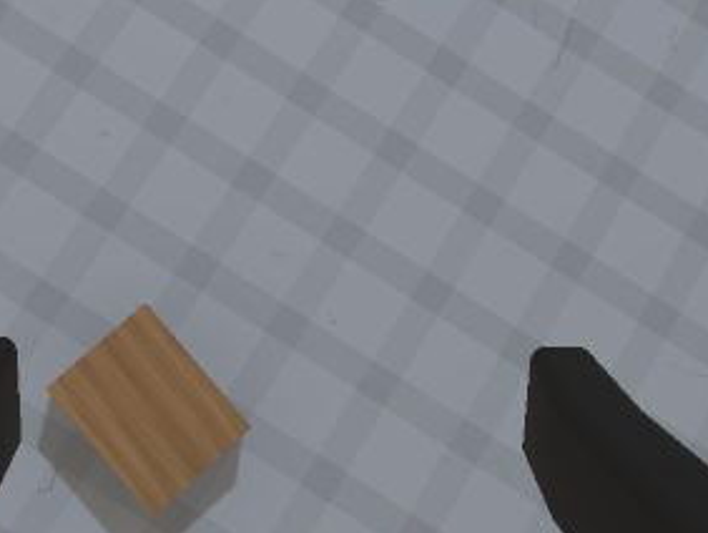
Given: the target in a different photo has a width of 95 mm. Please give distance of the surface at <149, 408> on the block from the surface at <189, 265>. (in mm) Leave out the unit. 37
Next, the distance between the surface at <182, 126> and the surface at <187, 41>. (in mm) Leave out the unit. 20
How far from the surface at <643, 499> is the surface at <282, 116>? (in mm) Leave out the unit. 165
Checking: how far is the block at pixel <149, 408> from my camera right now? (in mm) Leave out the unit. 228
